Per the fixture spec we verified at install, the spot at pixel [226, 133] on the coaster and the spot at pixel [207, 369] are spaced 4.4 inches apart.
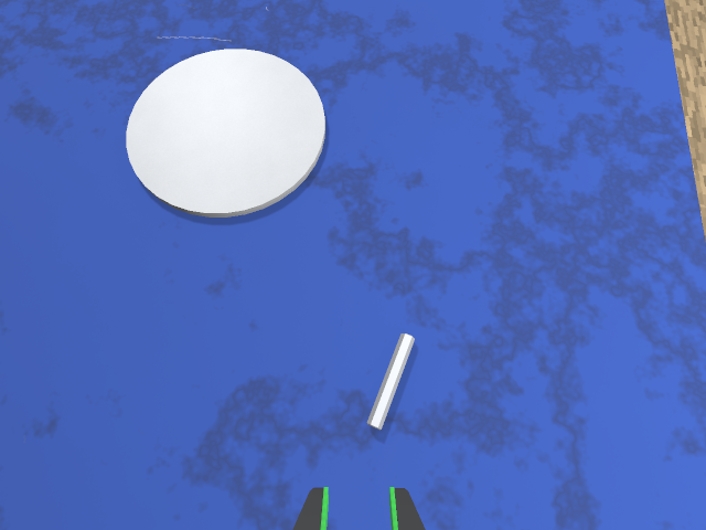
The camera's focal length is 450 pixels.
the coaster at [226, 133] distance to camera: 8.6 inches.
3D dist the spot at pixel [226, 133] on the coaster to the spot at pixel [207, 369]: 4.4 inches.
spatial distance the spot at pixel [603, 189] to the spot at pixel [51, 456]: 10.2 inches.
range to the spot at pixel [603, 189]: 8.3 inches.
